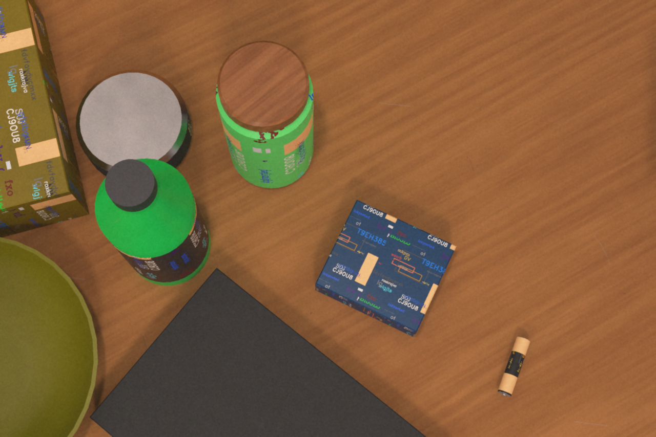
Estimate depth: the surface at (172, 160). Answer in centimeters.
about 77.1 cm
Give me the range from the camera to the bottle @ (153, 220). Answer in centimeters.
about 63.8 cm
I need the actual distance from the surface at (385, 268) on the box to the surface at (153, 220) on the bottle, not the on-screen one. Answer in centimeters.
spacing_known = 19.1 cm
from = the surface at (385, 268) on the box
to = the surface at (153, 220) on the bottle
19.1 cm
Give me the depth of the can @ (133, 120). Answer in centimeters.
about 76.6 cm
